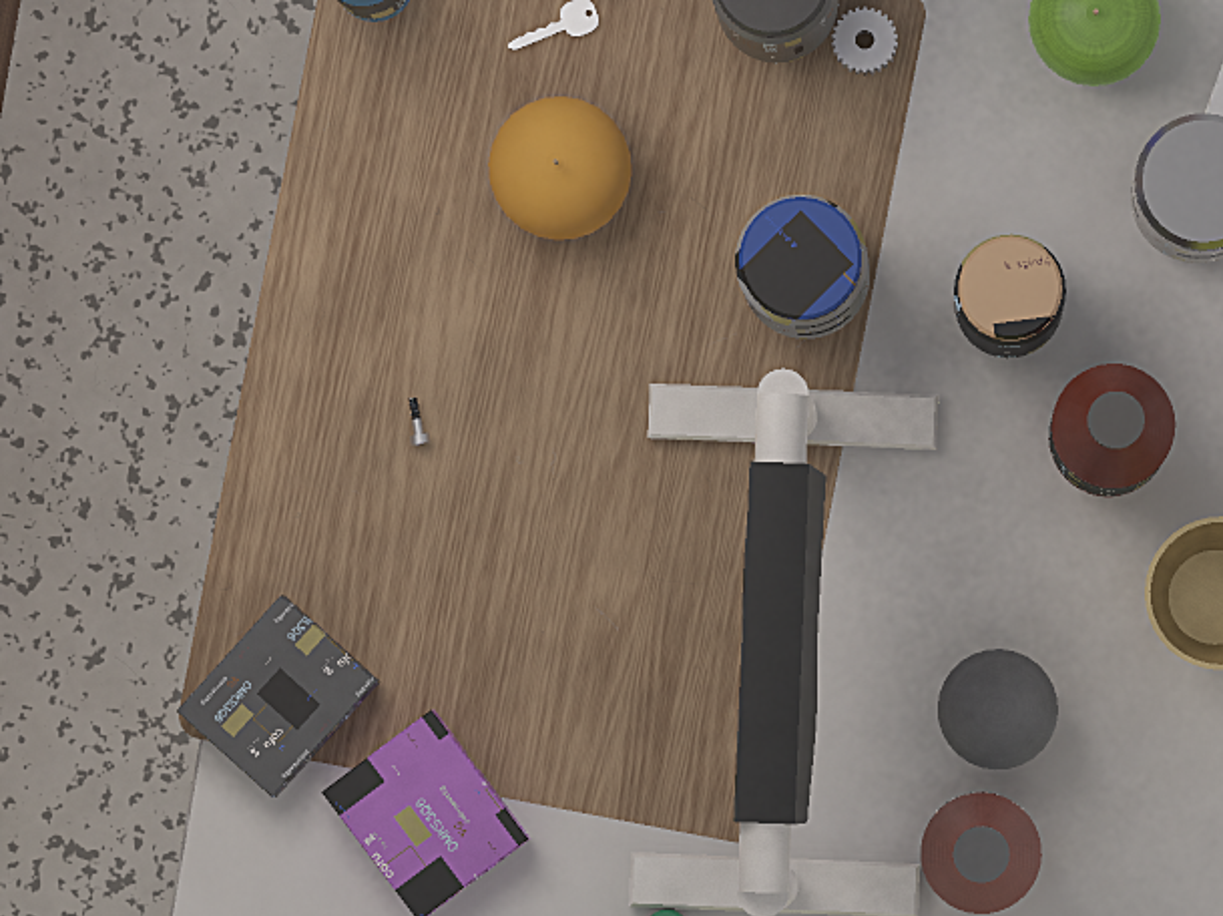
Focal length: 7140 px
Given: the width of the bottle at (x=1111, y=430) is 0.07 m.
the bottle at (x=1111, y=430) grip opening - 0.07 m
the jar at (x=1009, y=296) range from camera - 4.02 m
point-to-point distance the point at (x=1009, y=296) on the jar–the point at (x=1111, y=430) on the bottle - 0.12 m
